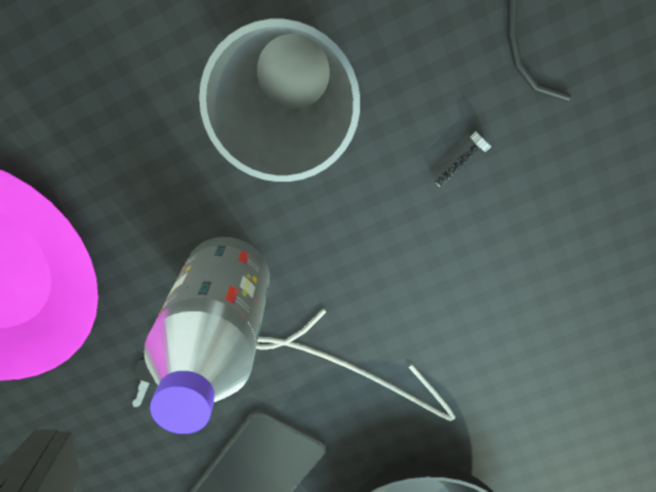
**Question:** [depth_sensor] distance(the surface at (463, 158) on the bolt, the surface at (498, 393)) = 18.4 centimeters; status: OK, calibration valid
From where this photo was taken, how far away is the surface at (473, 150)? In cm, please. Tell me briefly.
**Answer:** That's 33.3 cm.

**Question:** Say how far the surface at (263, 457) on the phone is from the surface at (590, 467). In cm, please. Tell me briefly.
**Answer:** It comes to 25.5 cm.

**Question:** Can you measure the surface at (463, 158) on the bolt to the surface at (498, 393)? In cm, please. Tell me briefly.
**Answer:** 18.4 cm

